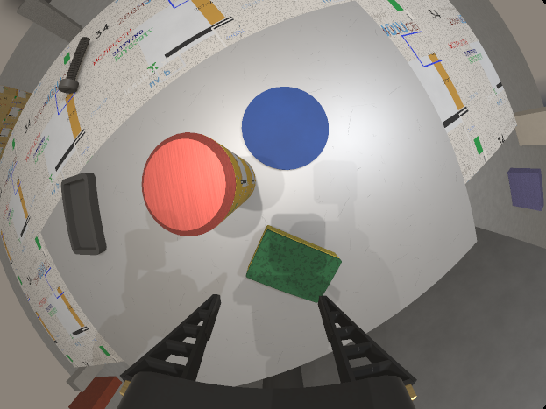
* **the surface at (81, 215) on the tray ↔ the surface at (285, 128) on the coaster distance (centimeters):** 32
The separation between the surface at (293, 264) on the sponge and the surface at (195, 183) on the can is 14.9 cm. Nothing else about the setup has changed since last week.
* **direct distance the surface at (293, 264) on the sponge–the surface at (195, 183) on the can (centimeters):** 14.9
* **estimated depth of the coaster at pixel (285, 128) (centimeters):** 21.7
